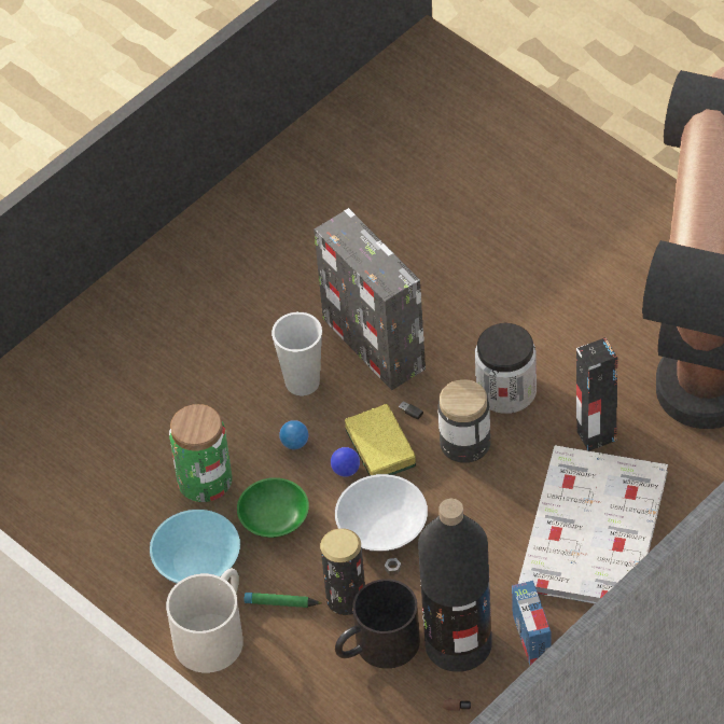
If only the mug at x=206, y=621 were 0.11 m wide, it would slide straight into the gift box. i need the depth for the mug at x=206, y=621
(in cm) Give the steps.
Actual span ≈ 9.0 cm
Opposite edges: (169, 624), (239, 619)
Span in the image = sqrt((239 - 169)^2 + (624 - 619)^2) = 70 px
Focal length ≈ 3310 px
Depth = focal length * actual span / span in the image = 3310 * 9.0 / 70 = 425.6 cm
